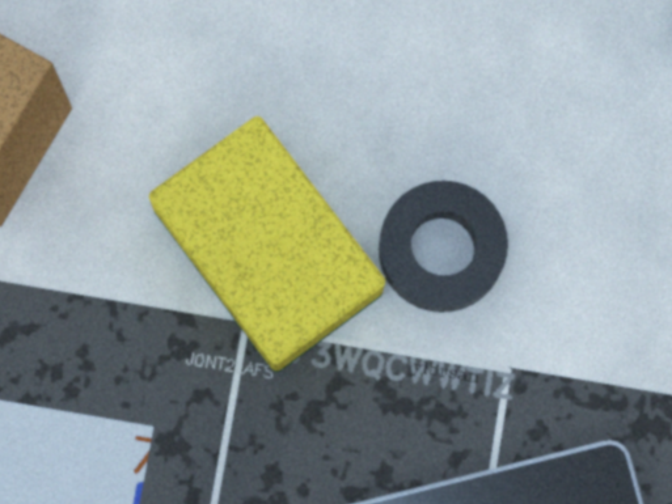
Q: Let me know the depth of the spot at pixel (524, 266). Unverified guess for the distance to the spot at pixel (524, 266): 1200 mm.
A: It's roughly 1065 mm from the lens.
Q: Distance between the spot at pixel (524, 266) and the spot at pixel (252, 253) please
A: Estimated: 140 mm.
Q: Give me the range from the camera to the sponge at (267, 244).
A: It's roughly 1029 mm from the lens.
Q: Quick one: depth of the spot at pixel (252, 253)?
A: Estimated at 1028 mm.
